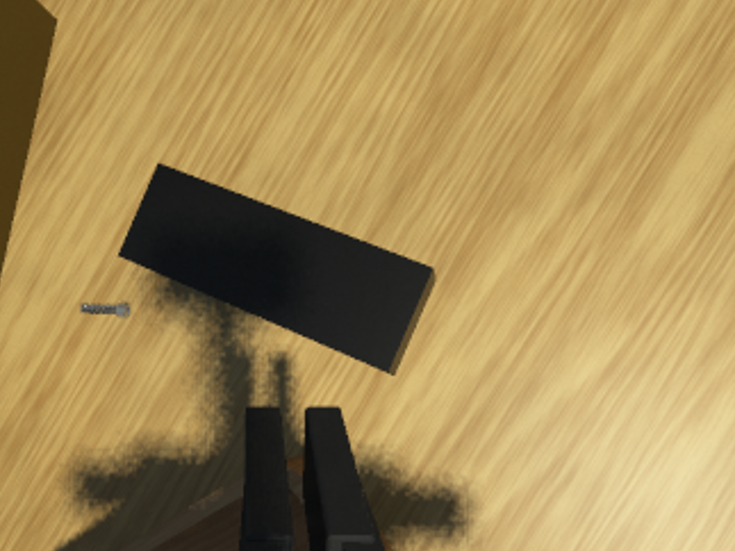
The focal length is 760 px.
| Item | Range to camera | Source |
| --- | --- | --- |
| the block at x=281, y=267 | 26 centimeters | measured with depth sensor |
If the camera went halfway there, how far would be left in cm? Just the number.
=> 13
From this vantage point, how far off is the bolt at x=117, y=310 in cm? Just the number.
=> 28.4
